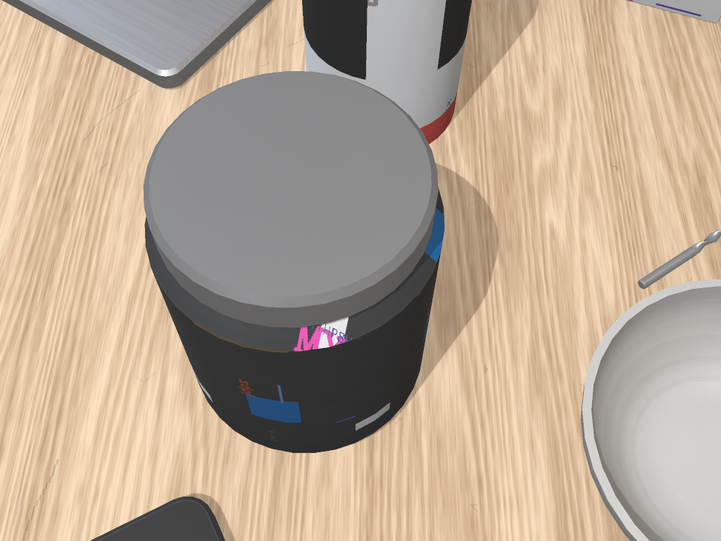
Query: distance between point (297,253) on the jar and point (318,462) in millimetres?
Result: Approximately 113 millimetres.
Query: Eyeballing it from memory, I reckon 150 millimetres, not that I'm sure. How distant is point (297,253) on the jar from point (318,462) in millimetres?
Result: Approximately 113 millimetres.
